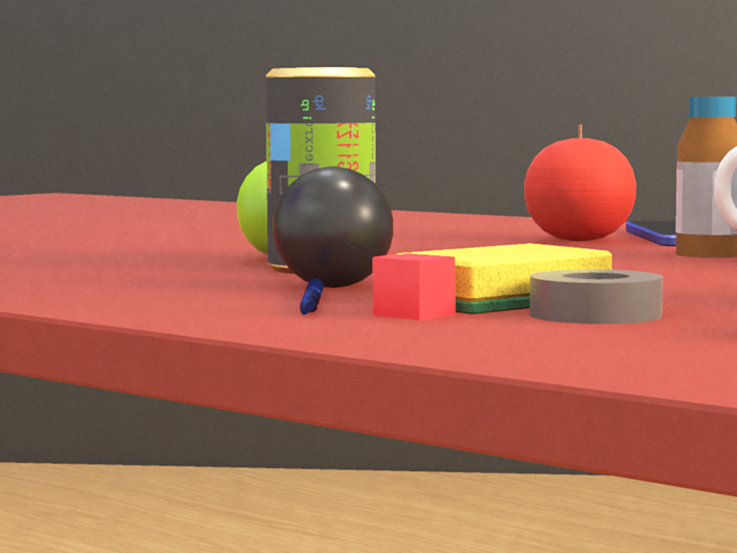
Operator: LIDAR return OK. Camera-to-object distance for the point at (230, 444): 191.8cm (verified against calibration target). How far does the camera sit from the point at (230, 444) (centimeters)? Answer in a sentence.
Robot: No need to estimate: it's 191.8cm.
